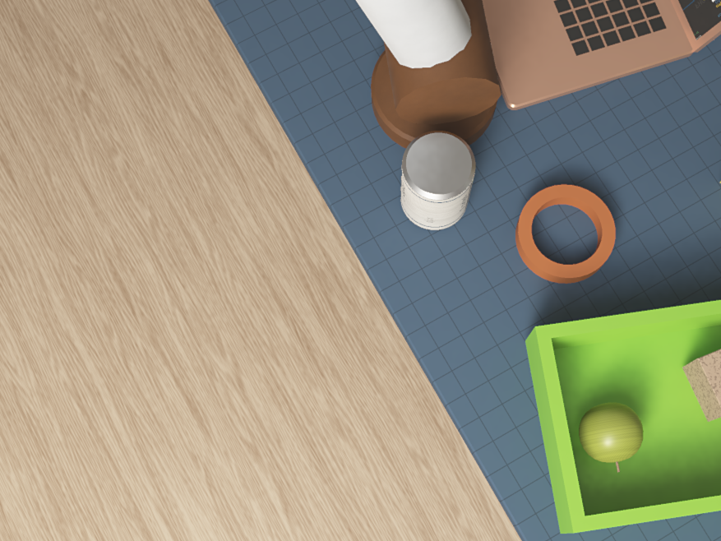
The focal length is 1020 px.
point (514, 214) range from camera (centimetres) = 111.3
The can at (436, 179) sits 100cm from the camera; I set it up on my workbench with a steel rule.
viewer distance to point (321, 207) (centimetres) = 184.2
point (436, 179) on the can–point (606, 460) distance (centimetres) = 32.1
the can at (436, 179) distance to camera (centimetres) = 100
